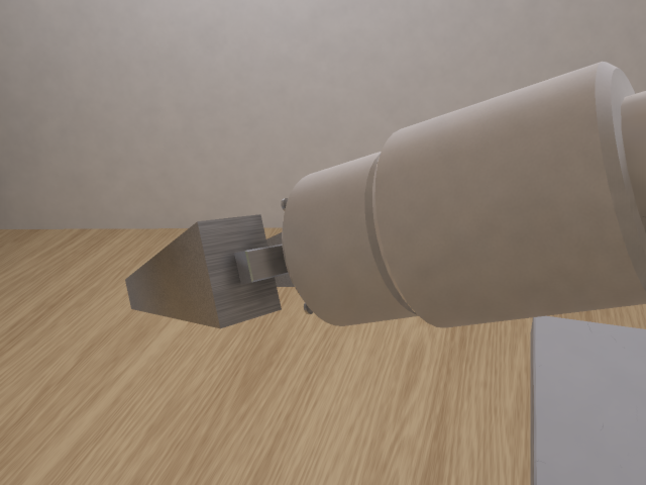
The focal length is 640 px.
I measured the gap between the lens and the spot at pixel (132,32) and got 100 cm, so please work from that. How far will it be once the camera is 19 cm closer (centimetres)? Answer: 81 cm.
